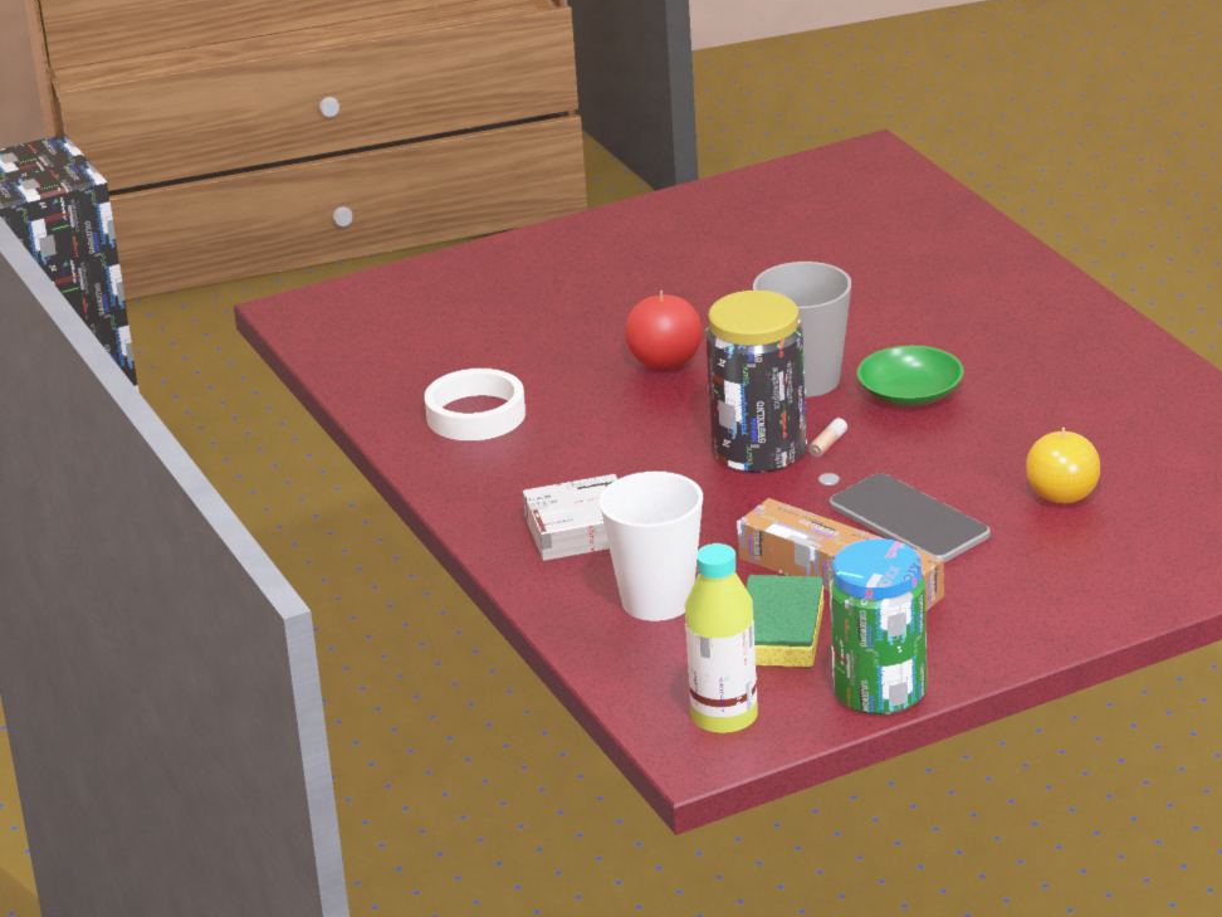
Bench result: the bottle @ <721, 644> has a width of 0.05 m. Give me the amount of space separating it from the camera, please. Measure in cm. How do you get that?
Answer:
Actual span: about 5.0 cm, as given
Opposite edges: (686, 640), (753, 636)
Span in pixels = sqrt((753 - 686)^2 + (640 - 636)^2) = 67 px
Focal length: about 3370 px
Distance from the camera = focal length * actual span / span in pixels = 3370 * 5.0 / 67 = 251.5 cm
